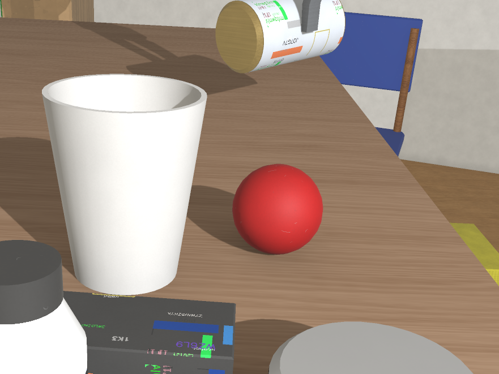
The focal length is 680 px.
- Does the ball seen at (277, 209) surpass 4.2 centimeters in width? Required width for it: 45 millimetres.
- Yes.
